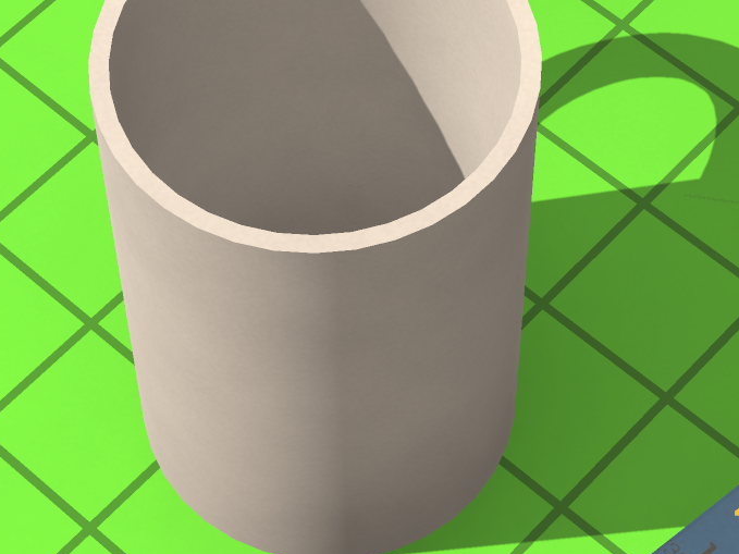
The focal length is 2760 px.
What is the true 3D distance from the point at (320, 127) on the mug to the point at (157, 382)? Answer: 5.6 cm
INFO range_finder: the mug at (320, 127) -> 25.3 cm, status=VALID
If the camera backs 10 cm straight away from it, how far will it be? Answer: 35.3 cm
